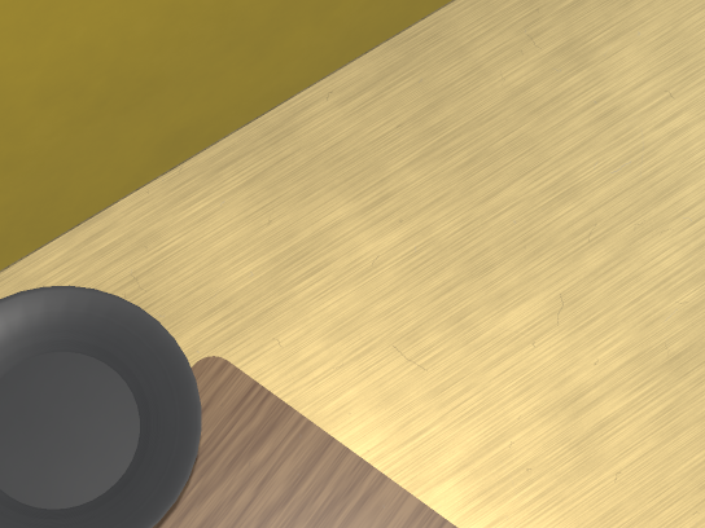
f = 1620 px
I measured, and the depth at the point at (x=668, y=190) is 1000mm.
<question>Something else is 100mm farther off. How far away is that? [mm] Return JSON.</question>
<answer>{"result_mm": 1100}</answer>
